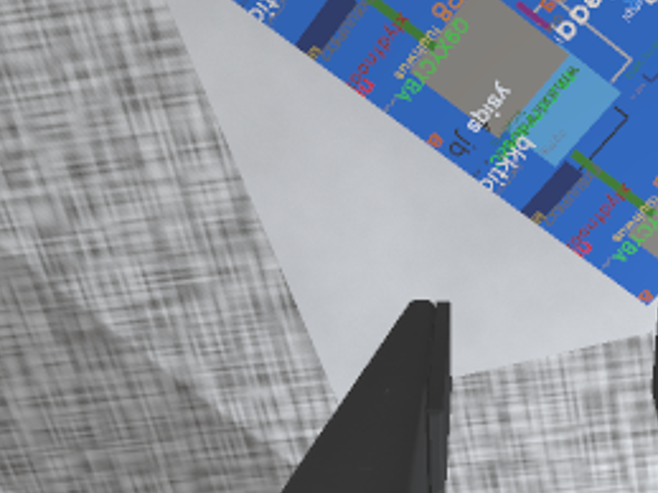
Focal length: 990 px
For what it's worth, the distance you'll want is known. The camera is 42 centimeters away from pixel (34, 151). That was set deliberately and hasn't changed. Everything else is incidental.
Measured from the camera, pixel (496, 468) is 45 centimeters away.
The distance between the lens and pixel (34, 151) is 42 centimeters.
